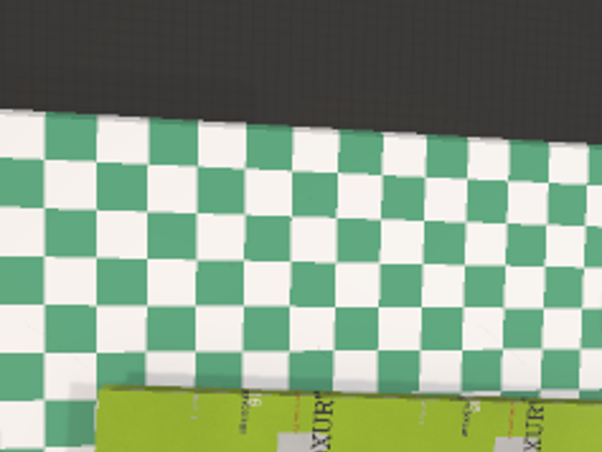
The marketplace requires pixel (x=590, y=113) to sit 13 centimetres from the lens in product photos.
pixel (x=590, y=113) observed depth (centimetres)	125.3
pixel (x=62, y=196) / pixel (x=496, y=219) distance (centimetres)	15
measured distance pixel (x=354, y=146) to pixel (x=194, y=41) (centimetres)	96.5
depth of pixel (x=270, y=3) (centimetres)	122.2
